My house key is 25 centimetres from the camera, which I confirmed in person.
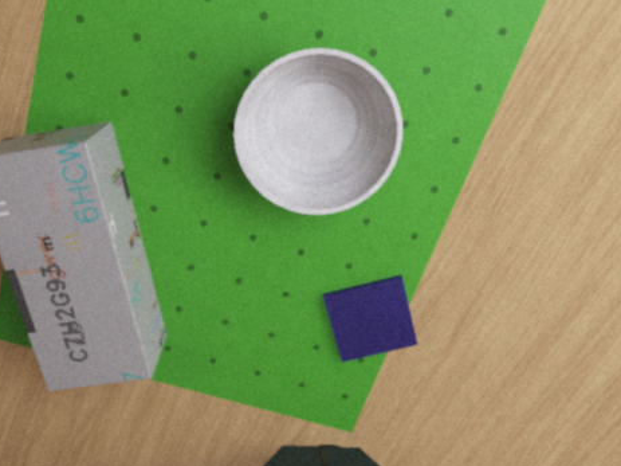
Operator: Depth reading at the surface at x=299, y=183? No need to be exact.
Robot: roughly 41 centimetres
